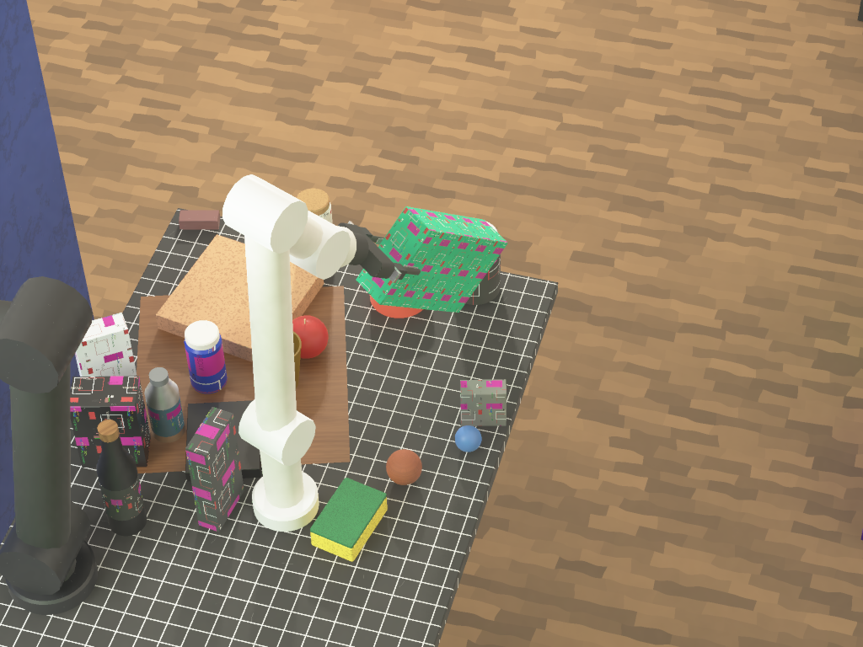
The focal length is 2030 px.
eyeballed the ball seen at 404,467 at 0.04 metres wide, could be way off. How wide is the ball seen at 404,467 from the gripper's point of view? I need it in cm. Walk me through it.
Depth: about 319.0 cm
Opposite edges: (386, 467), (421, 467)
Span in pixels = 421 - 386 = 35 px
True span = depth * span in pixels / focal length = 319.0 * 35 / 2030 = 5.5 cm
